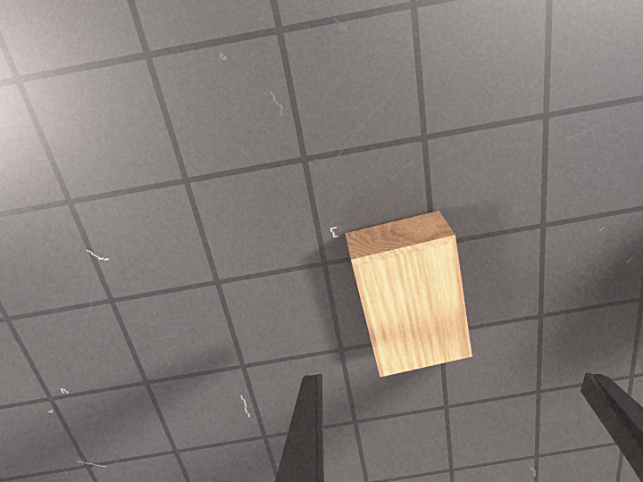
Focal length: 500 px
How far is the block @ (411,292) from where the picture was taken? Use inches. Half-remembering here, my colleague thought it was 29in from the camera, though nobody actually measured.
5in
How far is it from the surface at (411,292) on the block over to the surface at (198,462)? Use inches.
4.1in
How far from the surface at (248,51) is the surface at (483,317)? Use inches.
4in
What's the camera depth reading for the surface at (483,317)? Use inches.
6.1in
